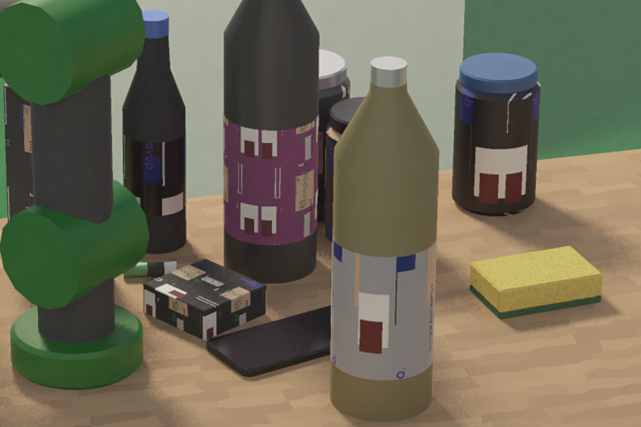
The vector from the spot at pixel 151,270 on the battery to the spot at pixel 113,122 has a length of 1.69 metres.
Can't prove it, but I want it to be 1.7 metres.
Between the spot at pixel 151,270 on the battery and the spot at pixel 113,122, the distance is 1.69 metres.
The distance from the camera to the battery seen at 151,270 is 2.82 metres.
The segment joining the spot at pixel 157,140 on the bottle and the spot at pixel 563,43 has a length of 2.49 metres.
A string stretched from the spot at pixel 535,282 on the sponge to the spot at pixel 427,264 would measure 0.25 metres.
